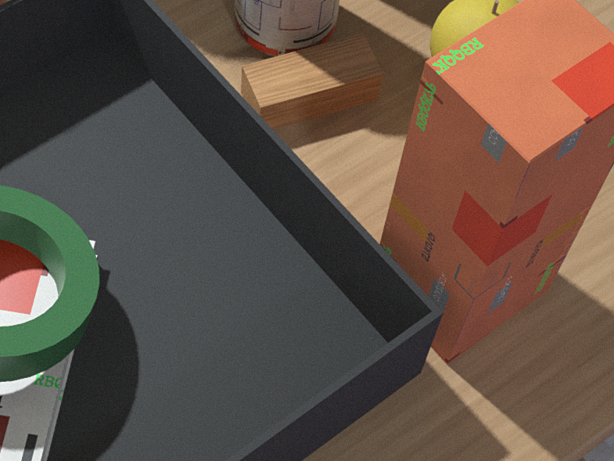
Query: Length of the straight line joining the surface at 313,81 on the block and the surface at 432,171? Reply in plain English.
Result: About 183 mm, straight-line.
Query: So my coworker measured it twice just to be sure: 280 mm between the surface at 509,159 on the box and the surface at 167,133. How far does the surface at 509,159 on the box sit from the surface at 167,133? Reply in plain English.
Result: I get 280 mm.
